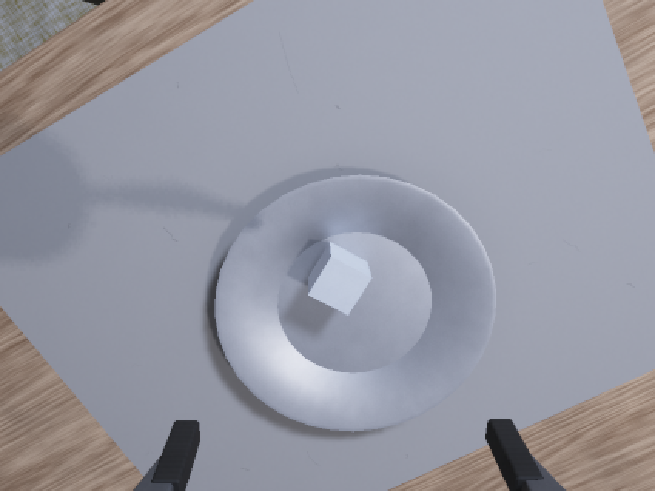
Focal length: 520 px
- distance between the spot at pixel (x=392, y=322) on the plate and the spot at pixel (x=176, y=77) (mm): 209
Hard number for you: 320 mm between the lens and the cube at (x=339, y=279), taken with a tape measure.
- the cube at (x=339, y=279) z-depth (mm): 320
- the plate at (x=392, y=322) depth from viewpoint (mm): 363
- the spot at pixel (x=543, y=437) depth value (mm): 403
